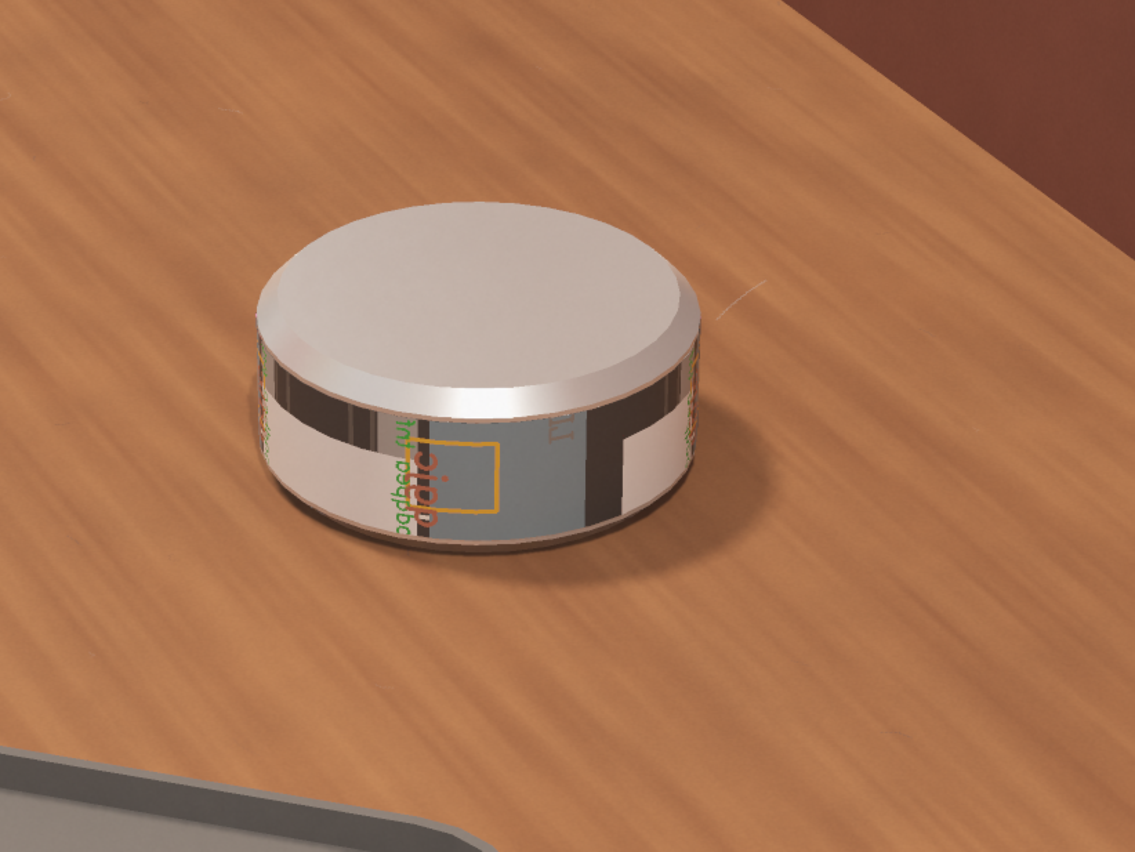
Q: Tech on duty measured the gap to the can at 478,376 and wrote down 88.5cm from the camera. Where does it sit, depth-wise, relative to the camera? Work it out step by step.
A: Depth ≈ 88.5 cm (as stated)
No estimate is needed, so the answer is 88.5 cm.
